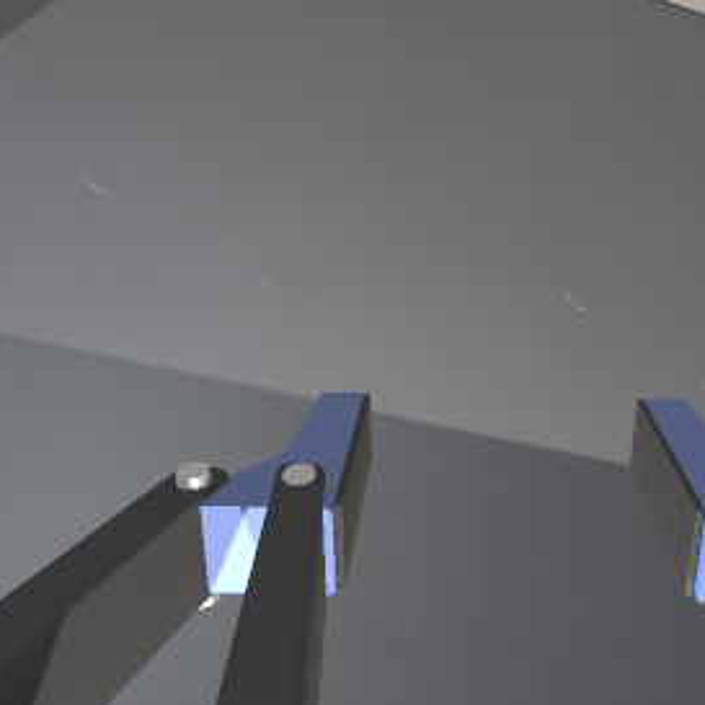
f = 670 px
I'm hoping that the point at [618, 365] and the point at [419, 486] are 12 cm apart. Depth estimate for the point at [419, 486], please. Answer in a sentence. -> The point at [419, 486] sits about 33.7 cm away.
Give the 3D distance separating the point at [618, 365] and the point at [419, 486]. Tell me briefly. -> 11.4 cm or so.
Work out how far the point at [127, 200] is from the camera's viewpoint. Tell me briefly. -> Somewhere near 30.7 cm.
